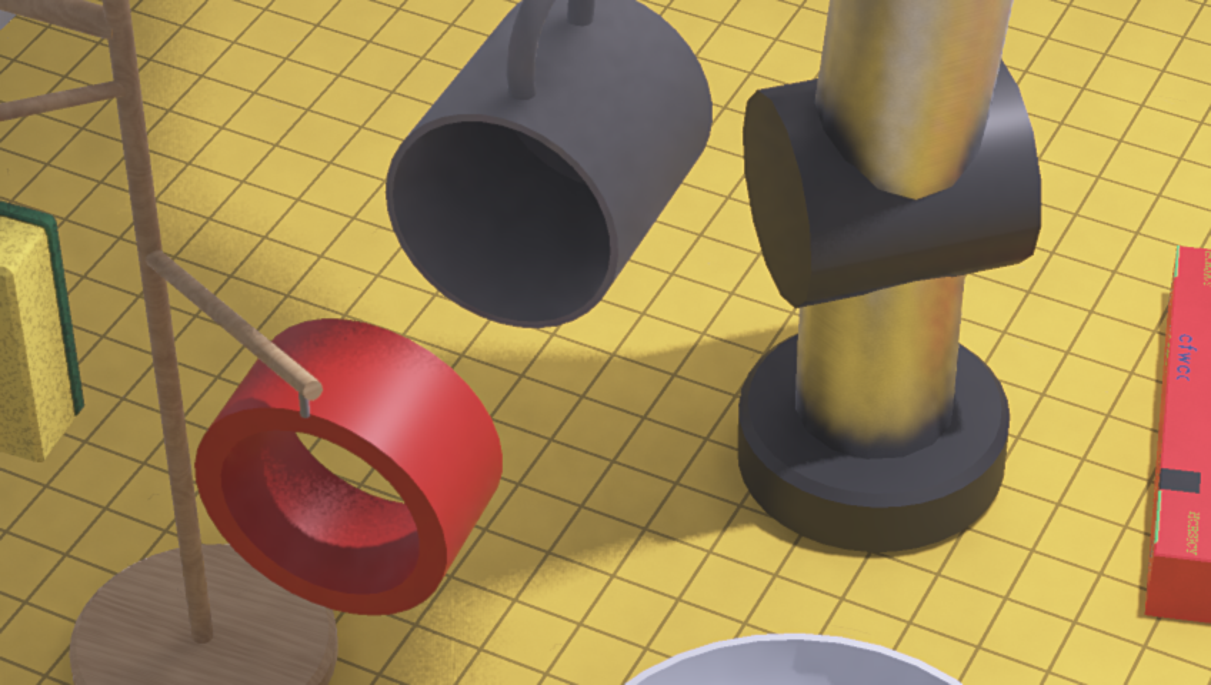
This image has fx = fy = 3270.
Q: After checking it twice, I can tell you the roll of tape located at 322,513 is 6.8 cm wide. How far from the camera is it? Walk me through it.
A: Real size ~ 6.8 cm (as stated)
Opposite edges: (233, 394), (467, 537)
Apparent size = sqrt((467 - 233)**2 + (537 - 394)**2) = 274 px
Depth = focal length * real size / apparent size = 3270 * 6.8 / 274 = 81.2 cm
